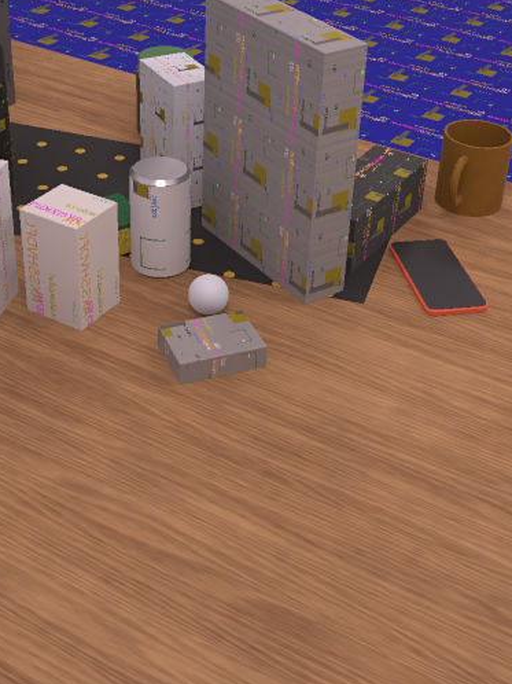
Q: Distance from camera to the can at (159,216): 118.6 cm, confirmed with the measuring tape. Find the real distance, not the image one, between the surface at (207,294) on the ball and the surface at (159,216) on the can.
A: ~10.5 cm
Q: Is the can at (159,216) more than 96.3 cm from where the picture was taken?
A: yes
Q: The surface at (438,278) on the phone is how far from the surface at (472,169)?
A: ~18.2 cm
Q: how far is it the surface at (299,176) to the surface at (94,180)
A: ~38.3 cm
